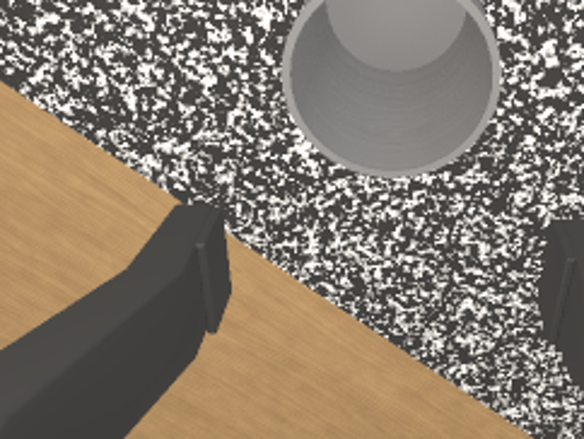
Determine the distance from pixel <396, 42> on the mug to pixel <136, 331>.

9.9 inches

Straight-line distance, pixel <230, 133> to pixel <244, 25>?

2.5 inches

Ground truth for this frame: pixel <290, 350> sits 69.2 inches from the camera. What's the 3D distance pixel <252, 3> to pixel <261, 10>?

0.2 inches

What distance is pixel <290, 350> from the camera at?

69.2 inches

